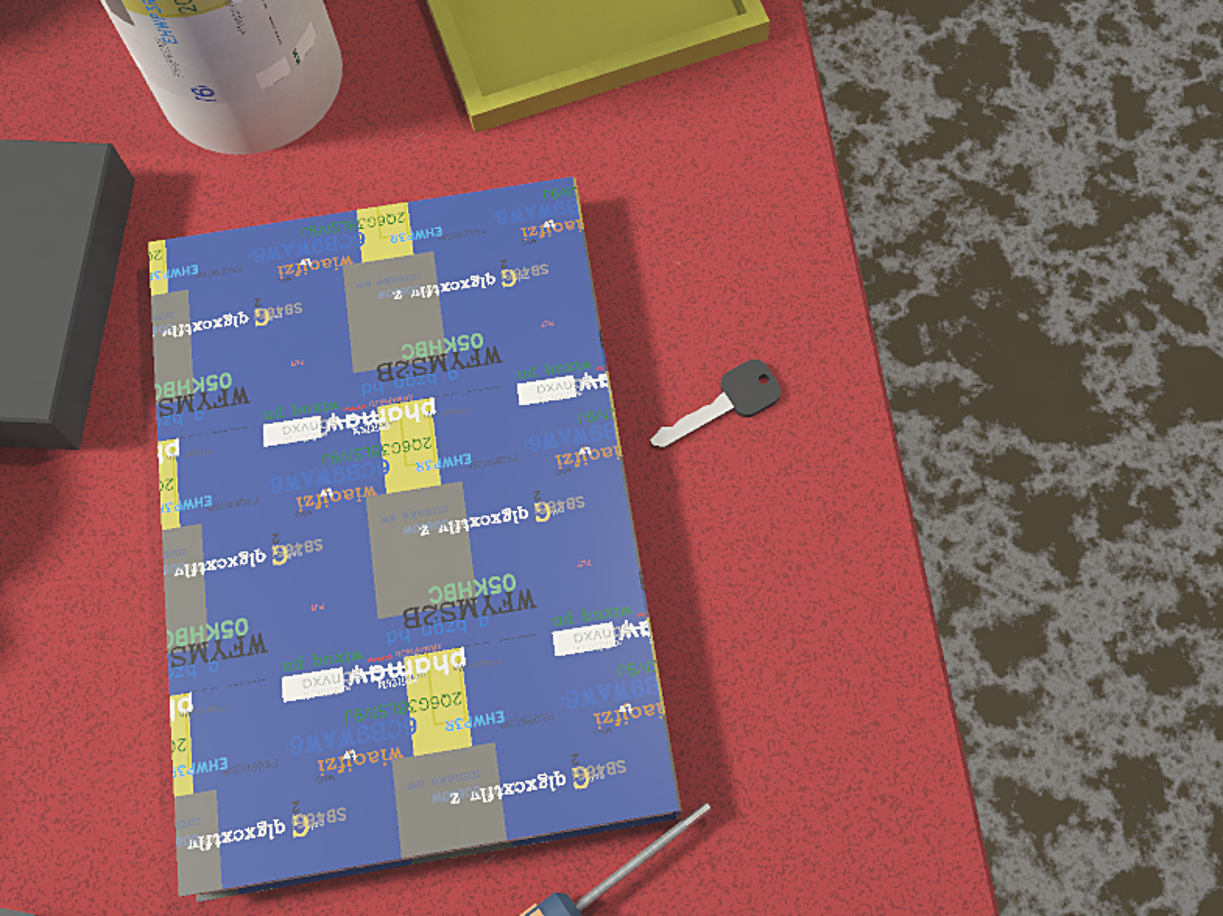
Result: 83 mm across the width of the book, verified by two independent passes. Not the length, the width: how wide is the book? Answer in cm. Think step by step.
Physical size ≈ 8.3 cm, as given
So the width is 8.3 cm.
